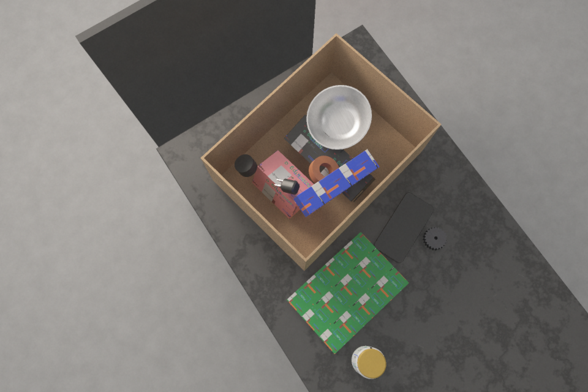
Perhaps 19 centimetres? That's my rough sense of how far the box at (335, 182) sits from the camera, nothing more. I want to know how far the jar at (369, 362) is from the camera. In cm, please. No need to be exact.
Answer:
102 centimetres
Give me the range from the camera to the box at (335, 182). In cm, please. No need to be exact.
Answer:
107 centimetres
